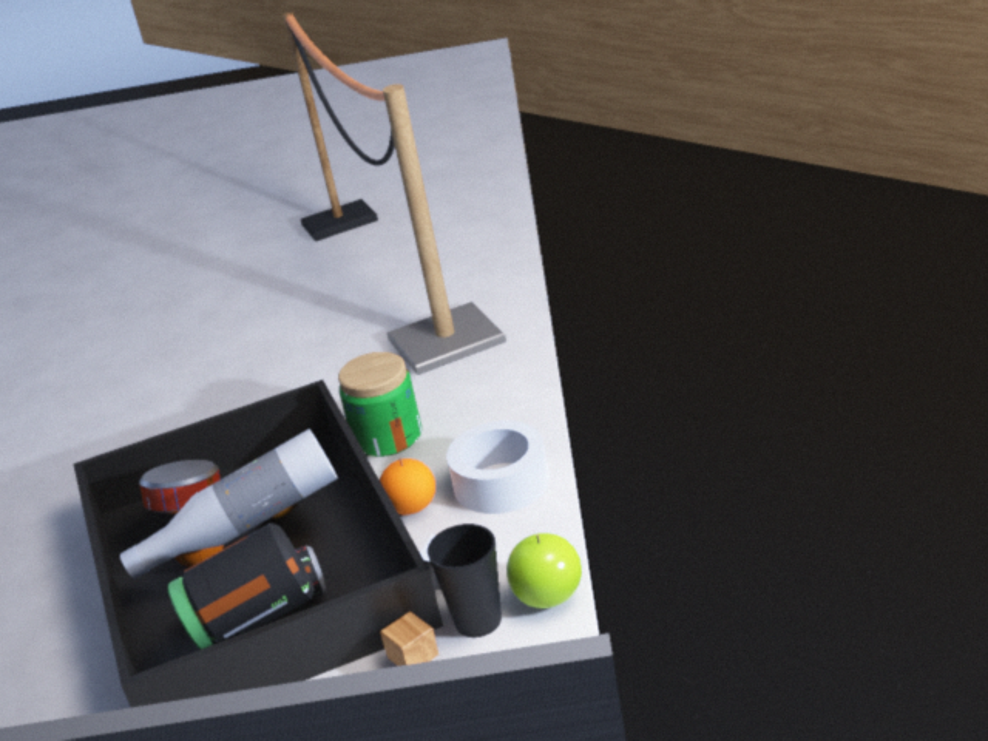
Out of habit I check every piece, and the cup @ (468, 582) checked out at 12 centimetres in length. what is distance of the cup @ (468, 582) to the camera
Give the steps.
Actual span = 12.0 cm (as stated)
Edges: (460, 524), (468, 636)
Span in the image = sqrt((468 - 460)^2 + (636 - 524)^2) = 112 px
Focal length ≈ 1390 px
Distance = focal length * actual span / span in the image = 1390 * 12.0 / 112 = 148.9 cm
